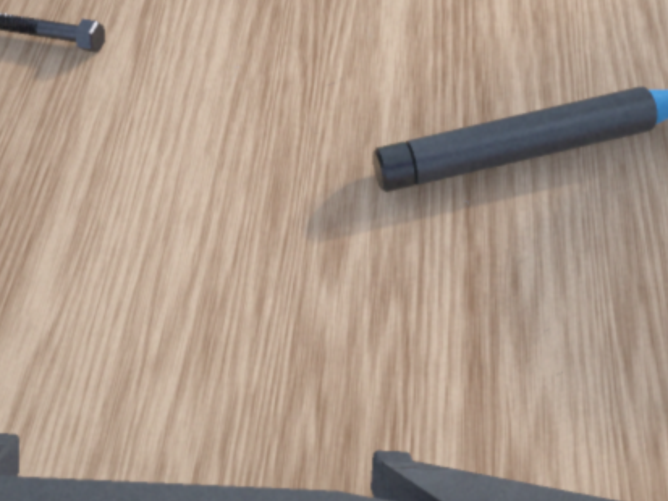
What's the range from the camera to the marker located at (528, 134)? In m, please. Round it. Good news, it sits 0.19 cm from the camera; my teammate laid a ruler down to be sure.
Roughly 0.19 m. The 0.19 cm figure must have the wrong number or unit.

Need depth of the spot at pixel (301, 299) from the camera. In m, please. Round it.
about 0.18 m

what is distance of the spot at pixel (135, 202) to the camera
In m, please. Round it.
about 0.2 m

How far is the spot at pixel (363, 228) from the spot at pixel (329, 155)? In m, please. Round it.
about 0.03 m

